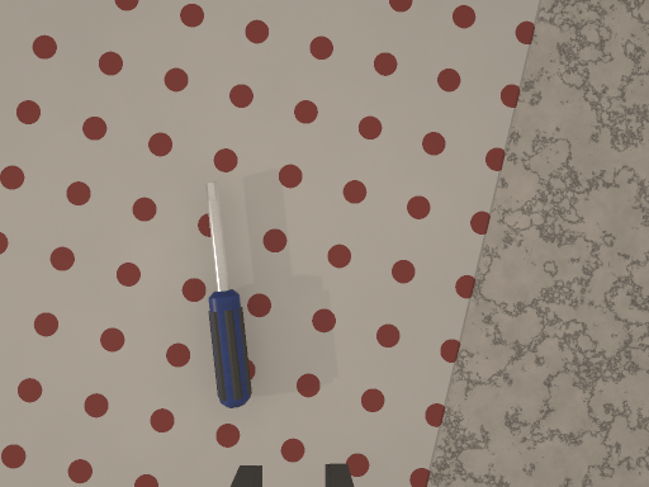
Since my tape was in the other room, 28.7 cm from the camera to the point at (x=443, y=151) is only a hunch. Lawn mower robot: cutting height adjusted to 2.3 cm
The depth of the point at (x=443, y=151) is 25.9 cm.
